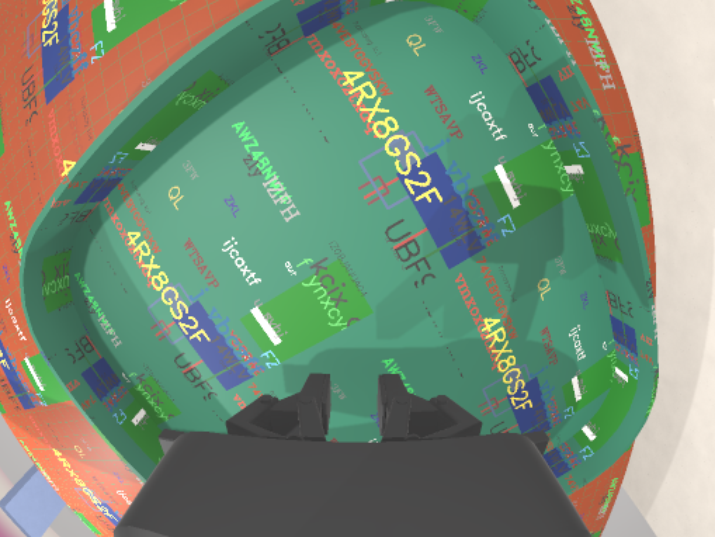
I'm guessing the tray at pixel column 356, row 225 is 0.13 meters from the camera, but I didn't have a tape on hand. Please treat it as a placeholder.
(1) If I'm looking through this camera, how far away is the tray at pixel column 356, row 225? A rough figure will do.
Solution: About 0.14 meters.
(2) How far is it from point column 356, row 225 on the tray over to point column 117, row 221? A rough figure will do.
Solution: About 0.13 meters.
